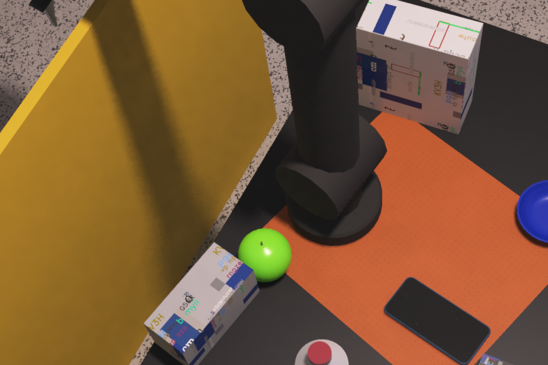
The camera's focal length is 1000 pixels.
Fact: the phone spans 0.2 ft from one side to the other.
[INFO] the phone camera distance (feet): 4.1
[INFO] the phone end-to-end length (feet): 0.4
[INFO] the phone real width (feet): 0.2
